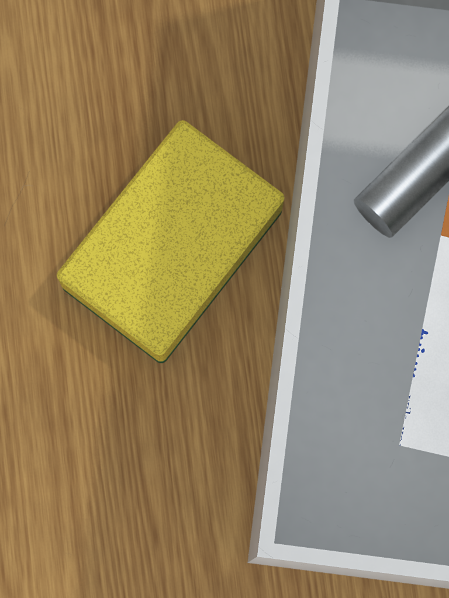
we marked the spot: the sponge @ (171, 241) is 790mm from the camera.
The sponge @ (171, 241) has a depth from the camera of 790mm.
